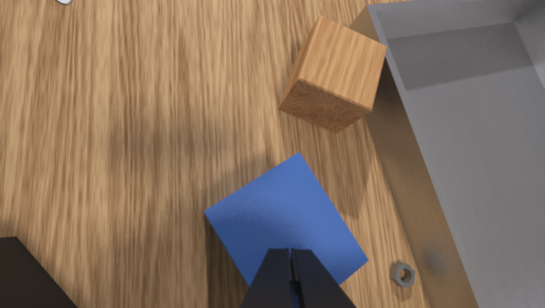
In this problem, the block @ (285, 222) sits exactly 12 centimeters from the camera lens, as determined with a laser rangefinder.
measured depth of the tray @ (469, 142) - 22 centimeters
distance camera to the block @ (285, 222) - 12 centimeters
